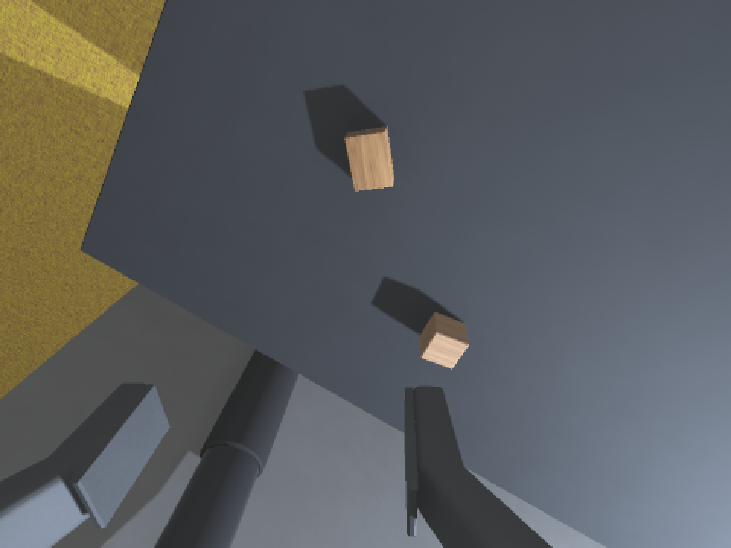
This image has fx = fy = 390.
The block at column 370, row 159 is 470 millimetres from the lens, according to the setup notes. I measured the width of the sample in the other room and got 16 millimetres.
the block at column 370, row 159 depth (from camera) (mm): 470
